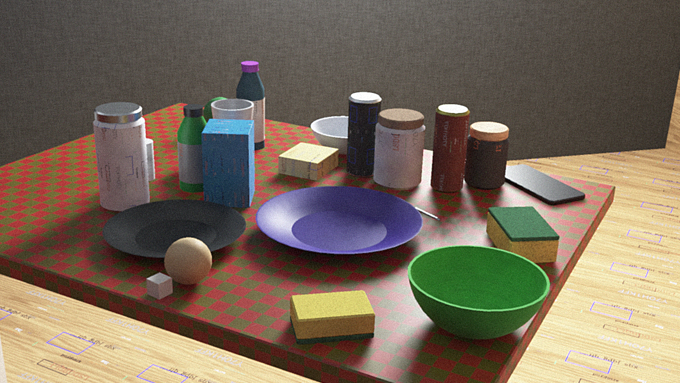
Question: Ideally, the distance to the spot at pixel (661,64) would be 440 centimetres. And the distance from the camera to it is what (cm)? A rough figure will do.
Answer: 433 centimetres.

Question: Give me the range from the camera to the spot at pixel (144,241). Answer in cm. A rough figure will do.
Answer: 109 centimetres.

